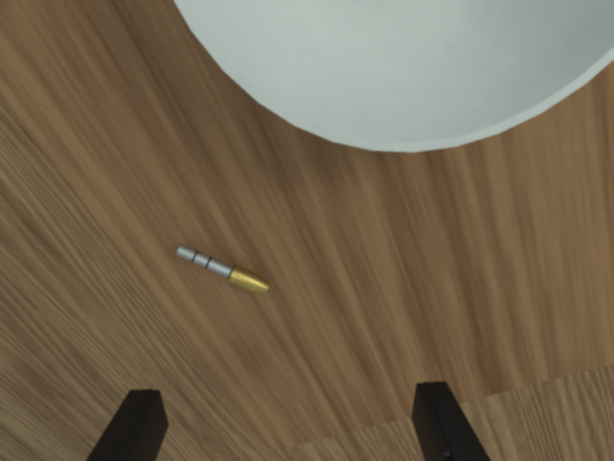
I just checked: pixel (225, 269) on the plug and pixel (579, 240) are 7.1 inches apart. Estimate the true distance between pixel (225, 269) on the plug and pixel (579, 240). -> 7.1 inches
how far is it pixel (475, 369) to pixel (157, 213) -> ~8.1 inches
